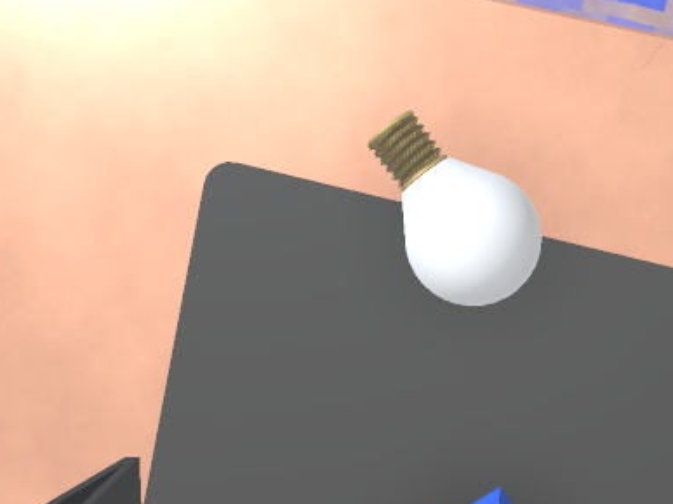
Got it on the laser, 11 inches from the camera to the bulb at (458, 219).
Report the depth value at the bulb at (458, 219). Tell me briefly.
According to the information above, 11 inches.

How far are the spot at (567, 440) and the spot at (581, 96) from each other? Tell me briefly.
Straight line: 5.9 inches.

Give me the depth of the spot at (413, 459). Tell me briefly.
The camera is 13.7 inches from the spot at (413, 459).

